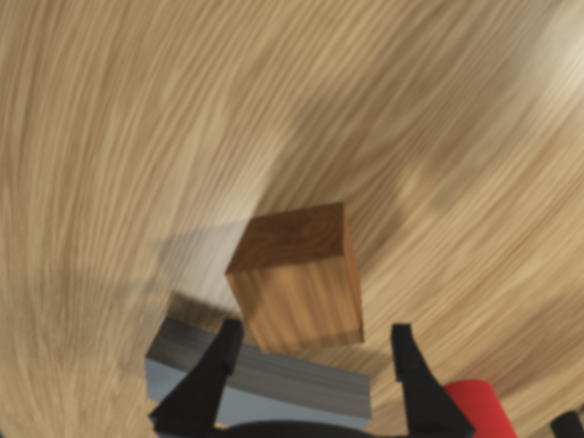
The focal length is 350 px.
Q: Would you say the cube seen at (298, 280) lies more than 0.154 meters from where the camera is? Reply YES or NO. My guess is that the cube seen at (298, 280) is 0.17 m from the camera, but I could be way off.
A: NO
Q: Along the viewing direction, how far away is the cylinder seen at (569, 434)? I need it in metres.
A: 0.216
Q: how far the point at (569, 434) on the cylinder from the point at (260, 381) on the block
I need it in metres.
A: 0.309
